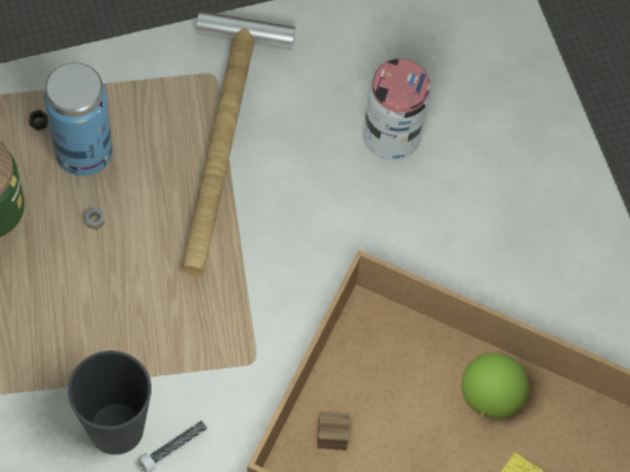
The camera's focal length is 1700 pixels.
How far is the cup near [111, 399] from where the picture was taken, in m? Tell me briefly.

The depth is 1.73 m.

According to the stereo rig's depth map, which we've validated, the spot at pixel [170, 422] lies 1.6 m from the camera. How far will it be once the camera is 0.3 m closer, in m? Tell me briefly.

That would be 1.3 m.

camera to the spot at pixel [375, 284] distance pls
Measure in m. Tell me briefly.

1.65 m from the camera.

